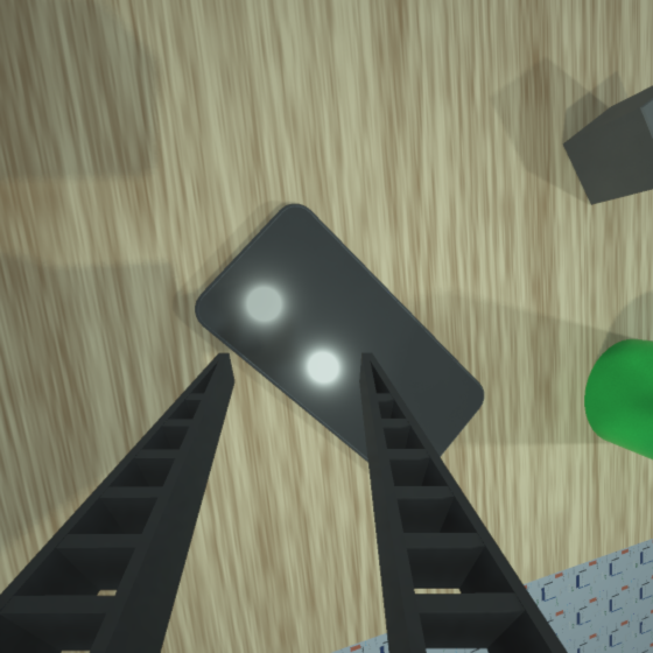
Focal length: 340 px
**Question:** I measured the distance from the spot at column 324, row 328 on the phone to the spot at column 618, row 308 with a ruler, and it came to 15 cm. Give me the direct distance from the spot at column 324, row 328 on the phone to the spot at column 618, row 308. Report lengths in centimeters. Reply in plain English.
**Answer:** According to the information above, 15 cm.

